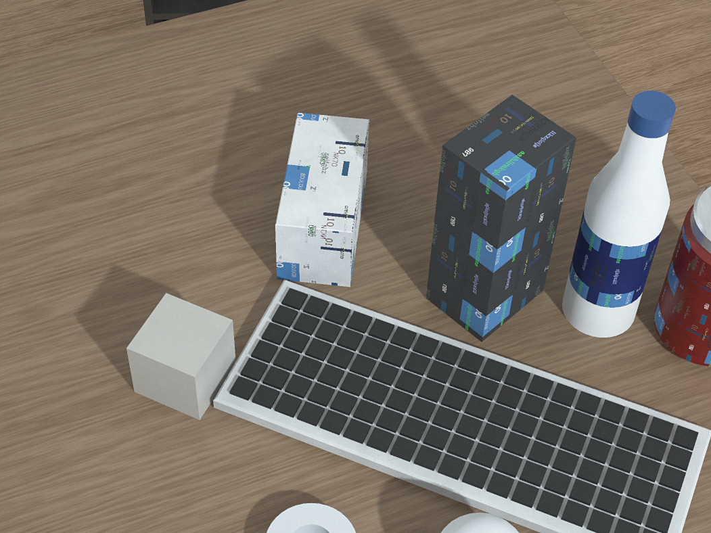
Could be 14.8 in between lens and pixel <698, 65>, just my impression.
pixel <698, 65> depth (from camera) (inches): 101.6
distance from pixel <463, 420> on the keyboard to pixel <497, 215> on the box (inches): 6.4
